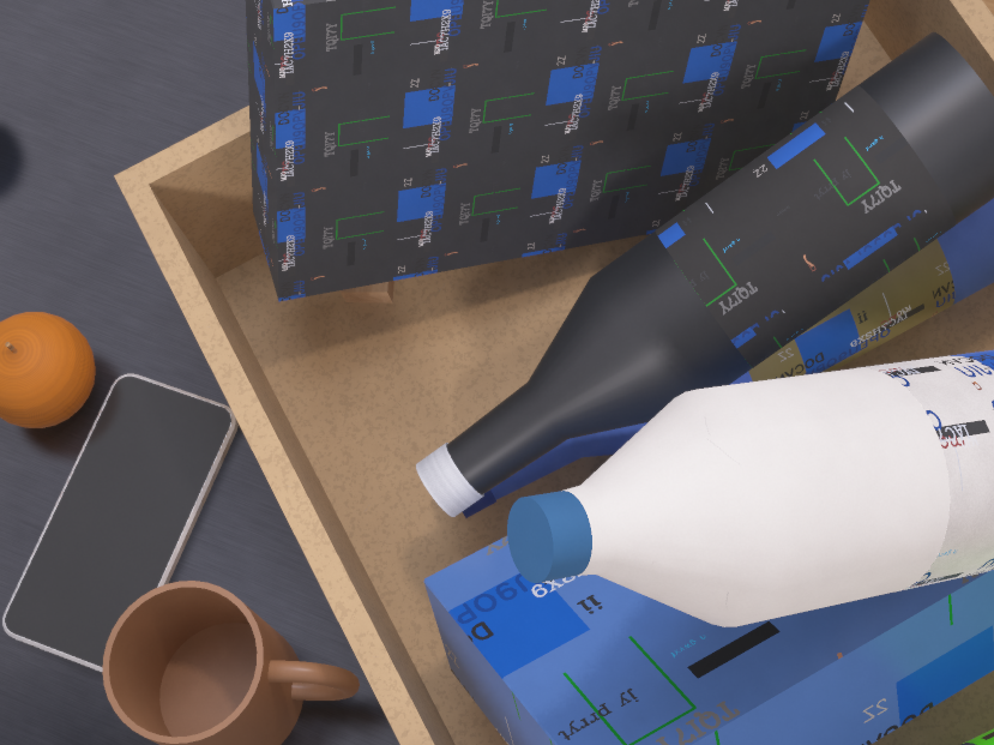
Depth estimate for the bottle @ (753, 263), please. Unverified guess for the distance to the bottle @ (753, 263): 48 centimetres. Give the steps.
Actual size ≈ 7.4 cm
Opposite edges: (662, 226), (760, 362)
Size in the image = √((760 − 662)² + (362 − 226)²) = 168 px
Focal length ≈ 1890 px
Depth = focal length × actual size / size in the image = 1890 × 7.4 / 168 = 83.2 cm
